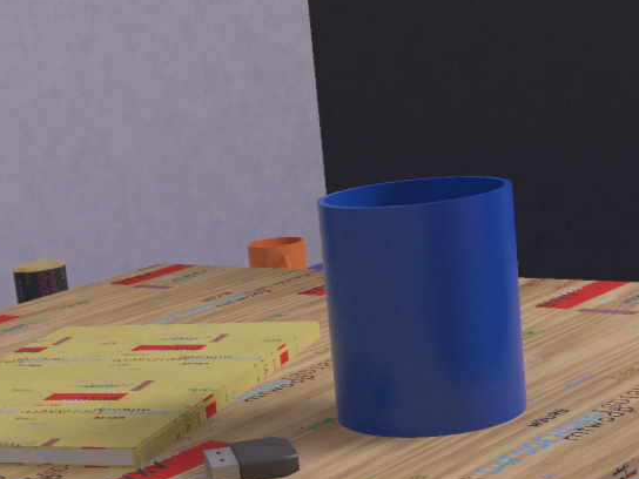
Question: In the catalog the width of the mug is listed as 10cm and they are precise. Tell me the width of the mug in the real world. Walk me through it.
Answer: Physical span ≈ 10.0 cm, as given
There's nothing to calculate: the width is 10.0 cm.
